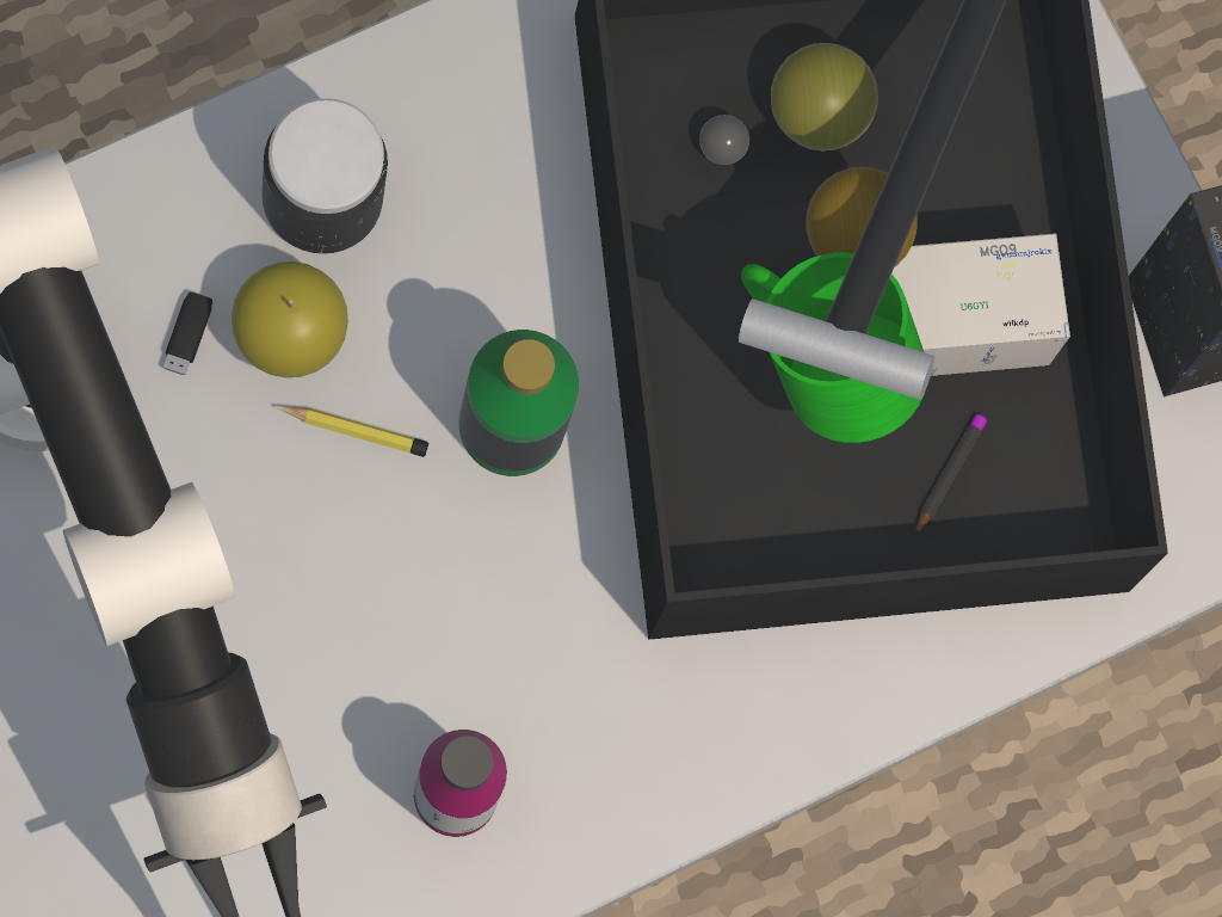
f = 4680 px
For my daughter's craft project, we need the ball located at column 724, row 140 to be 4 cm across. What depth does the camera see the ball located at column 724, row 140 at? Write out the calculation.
Physical span ≈ 3.0 cm
Edges: (699, 139), (748, 139)
Span in pixels = 748 - 699 = 49 px
Distance = focal length × physical span / span in pixels = 4680 × 3.0 / 49 = 286.5 cm
